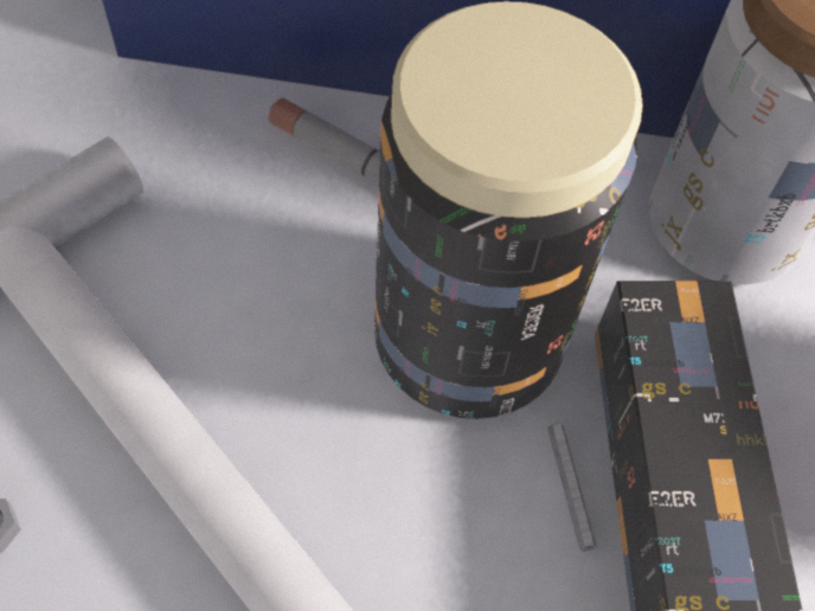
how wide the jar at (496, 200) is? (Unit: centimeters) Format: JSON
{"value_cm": 6.7}

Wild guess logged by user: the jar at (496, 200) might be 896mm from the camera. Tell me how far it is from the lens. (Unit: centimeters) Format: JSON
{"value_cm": 26.5}

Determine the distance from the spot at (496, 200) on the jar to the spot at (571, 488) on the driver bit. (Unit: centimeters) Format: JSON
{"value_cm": 14}

